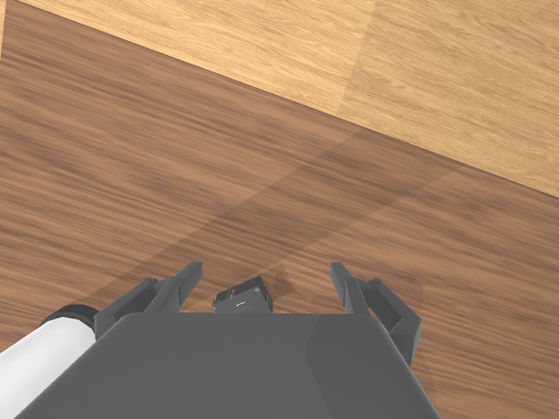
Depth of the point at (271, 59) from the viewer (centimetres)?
About 111.3 centimetres.
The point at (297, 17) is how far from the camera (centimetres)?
The point at (297, 17) sits about 108 centimetres away.
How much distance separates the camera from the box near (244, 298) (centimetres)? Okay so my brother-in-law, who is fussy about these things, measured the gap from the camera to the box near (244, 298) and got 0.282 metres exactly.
That's given as 28.2 centimetres.
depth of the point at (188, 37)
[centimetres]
109.2 centimetres.
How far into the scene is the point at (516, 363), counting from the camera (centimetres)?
That's 33.6 centimetres.
